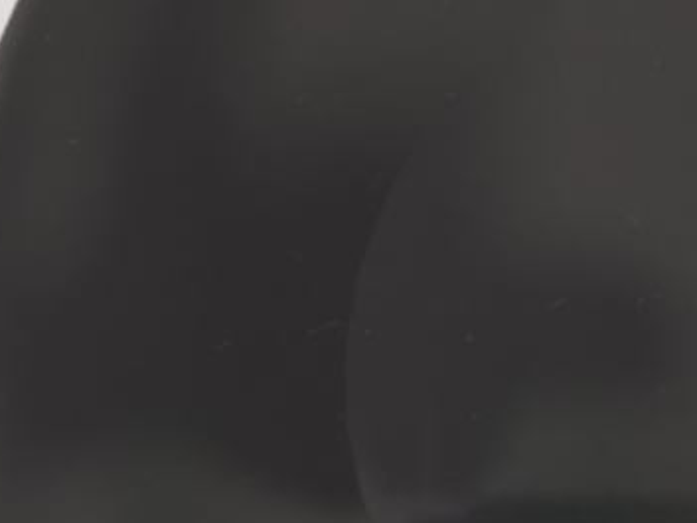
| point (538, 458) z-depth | 0.128 m |
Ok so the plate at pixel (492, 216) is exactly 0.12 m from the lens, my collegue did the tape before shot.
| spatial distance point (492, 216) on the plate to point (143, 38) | 0.057 m |
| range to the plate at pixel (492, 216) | 0.12 m |
